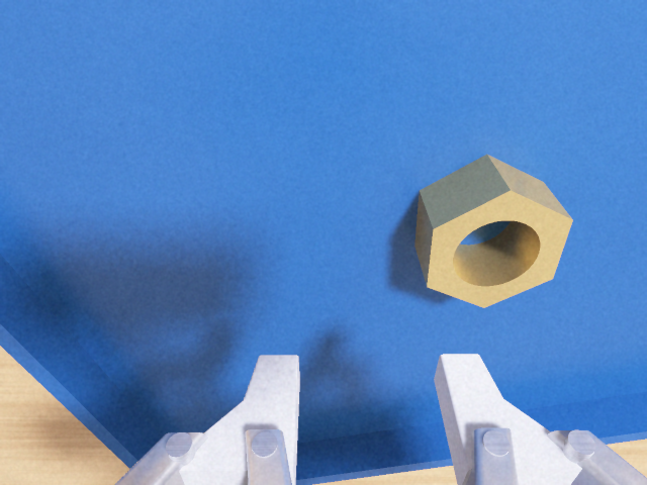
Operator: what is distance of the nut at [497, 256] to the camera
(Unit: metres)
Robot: Approximately 0.15 m.
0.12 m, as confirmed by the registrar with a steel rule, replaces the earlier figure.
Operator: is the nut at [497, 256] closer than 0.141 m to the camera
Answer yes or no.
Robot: Yes
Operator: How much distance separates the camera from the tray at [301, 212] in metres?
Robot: The camera is 0.118 m from the tray at [301, 212].
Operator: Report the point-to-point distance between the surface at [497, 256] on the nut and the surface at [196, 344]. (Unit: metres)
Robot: It comes to 0.096 m.
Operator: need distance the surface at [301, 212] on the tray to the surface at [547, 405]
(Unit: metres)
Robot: I get 0.13 m.
